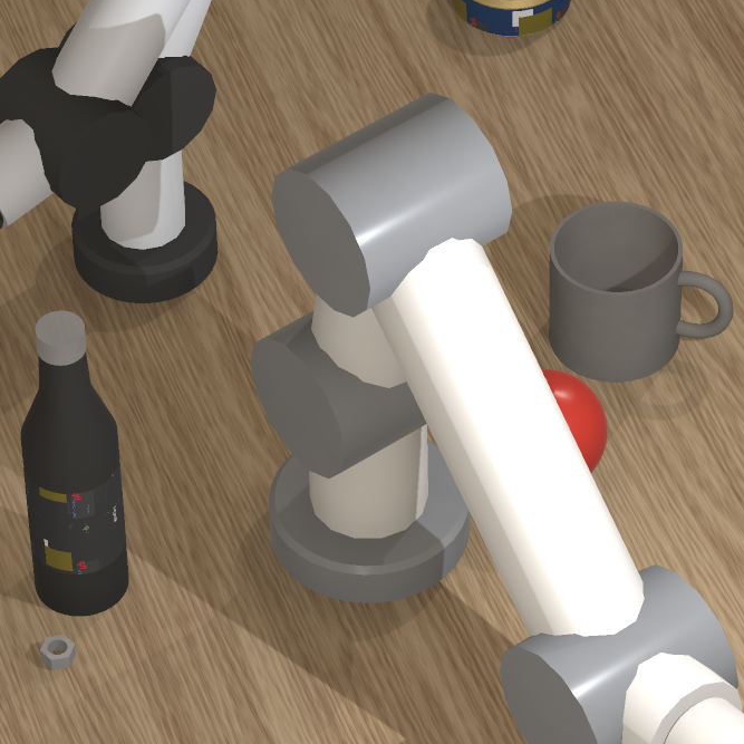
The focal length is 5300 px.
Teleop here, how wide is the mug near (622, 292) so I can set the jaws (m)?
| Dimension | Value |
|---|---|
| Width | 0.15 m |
0.15
